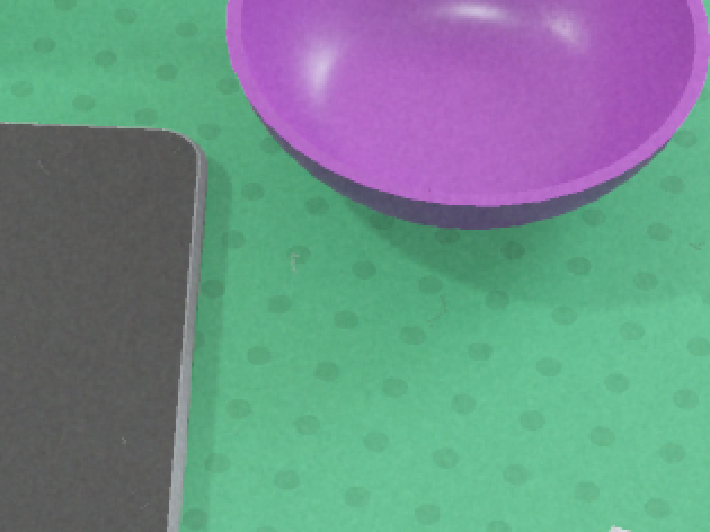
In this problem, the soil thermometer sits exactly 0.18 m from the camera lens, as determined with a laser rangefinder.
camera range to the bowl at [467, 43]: 0.64 m
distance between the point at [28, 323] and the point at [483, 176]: 0.1 m
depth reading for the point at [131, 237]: 0.6 m
